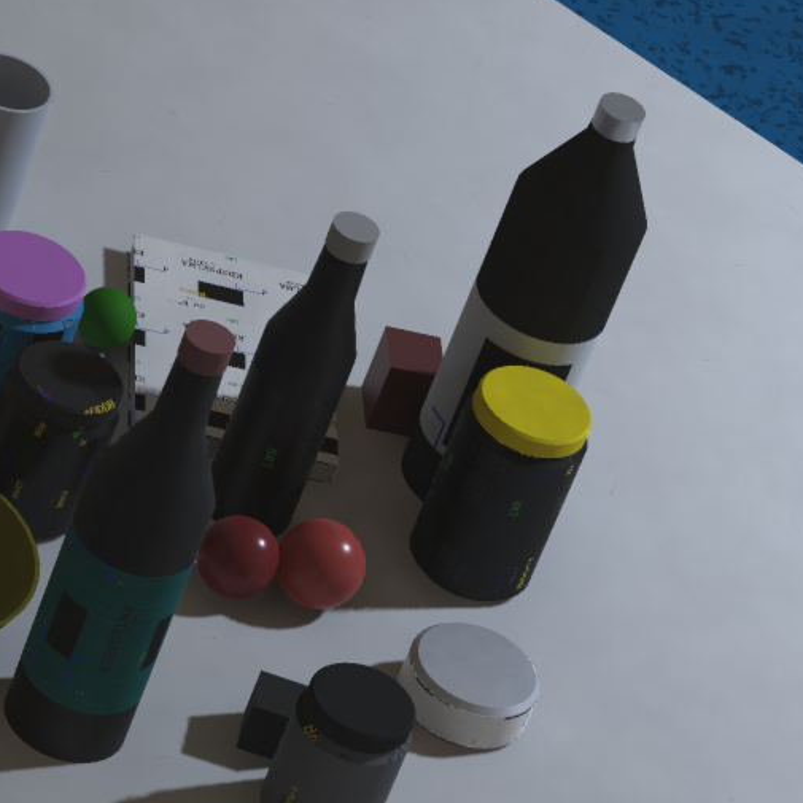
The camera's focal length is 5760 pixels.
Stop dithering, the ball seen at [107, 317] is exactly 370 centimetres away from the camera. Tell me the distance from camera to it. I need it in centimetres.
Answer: 370
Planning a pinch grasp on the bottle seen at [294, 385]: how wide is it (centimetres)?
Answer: 6
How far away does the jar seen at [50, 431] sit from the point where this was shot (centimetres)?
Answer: 350
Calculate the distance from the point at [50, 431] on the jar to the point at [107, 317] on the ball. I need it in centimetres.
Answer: 22
